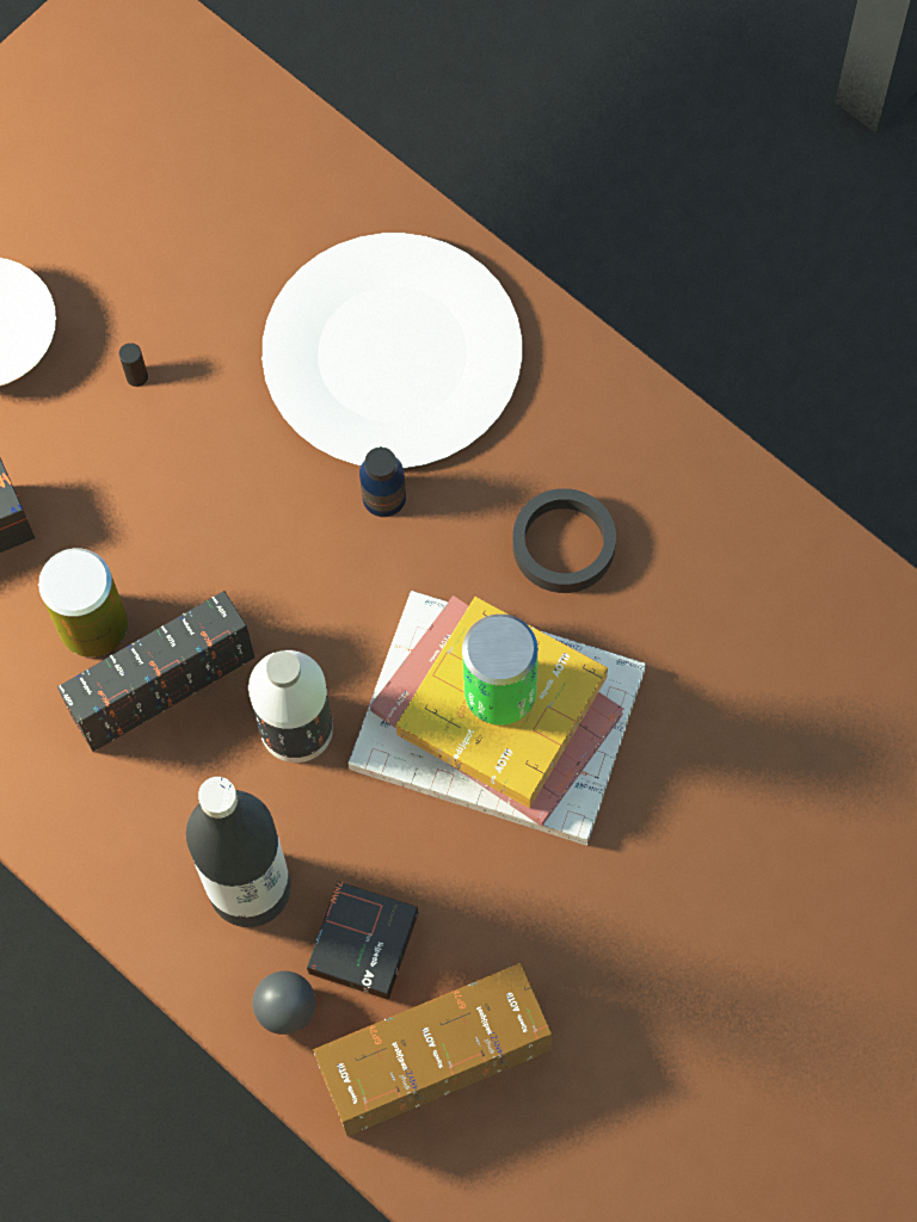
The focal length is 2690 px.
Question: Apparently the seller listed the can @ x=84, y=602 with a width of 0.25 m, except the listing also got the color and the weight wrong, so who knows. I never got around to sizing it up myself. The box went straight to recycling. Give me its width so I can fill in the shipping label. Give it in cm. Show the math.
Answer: Depth ≈ 244.5 cm
Opposite edges: (50, 615), (116, 590)
Span in pixels = √((116 − 50)² + (615 − 590)²) = 71 px
Real span = depth × span in pixels / focal length = 244.5 × 71 / 2690 = 6.5 cm
